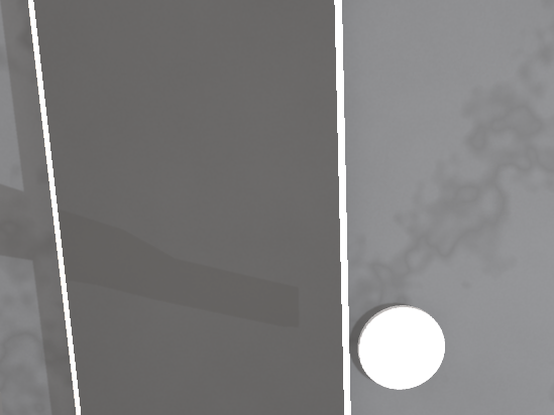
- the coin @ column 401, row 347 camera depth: 0.143 meters
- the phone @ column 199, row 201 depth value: 0.13 meters
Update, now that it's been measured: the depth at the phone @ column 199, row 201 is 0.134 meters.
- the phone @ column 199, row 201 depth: 0.134 meters
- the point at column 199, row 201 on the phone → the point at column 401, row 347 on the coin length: 0.073 meters
